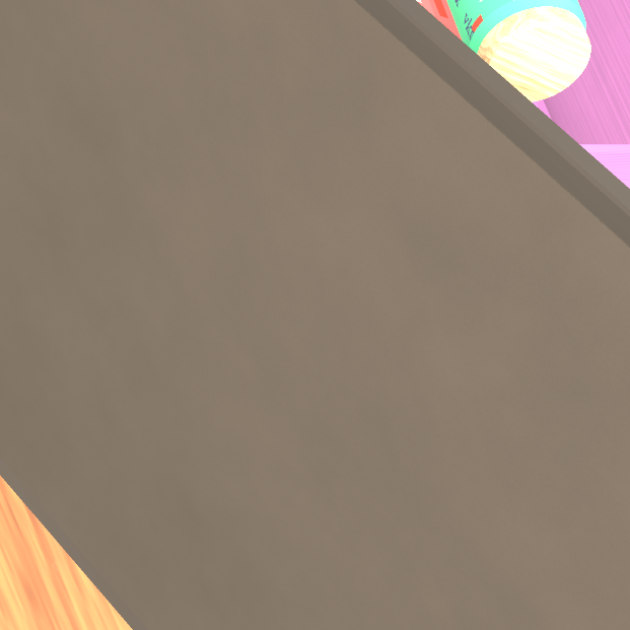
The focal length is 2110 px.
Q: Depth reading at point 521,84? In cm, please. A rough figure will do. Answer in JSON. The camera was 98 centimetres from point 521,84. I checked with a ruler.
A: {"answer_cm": 98}
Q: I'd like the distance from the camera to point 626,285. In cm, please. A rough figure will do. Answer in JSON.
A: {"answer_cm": 48}
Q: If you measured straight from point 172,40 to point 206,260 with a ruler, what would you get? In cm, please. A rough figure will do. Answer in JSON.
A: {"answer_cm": 7}
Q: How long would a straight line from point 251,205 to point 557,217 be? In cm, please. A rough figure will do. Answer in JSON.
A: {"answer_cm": 11}
